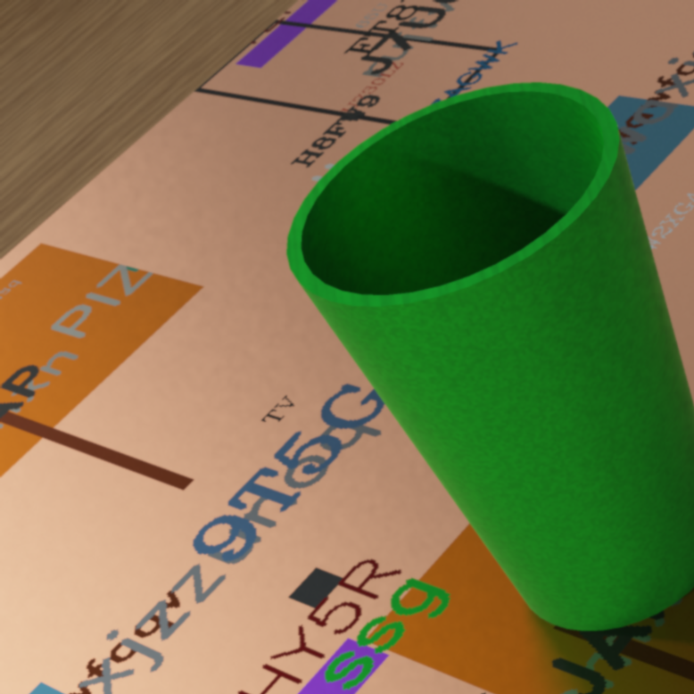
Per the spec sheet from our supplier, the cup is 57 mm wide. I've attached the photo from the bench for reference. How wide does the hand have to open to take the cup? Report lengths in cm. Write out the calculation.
Physical span = 5.7 cm (from the question)
So the width is 5.7 cm.
